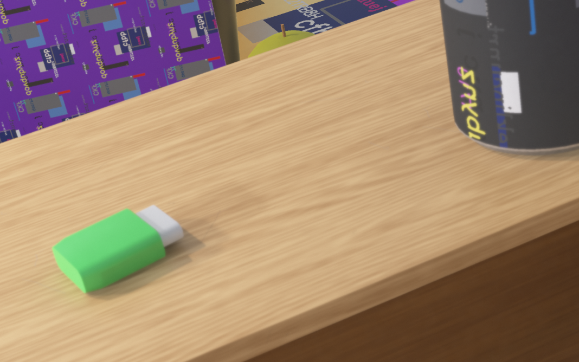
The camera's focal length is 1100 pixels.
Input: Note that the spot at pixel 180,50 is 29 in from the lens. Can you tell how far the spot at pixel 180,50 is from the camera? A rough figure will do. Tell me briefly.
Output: 29 in from the camera.
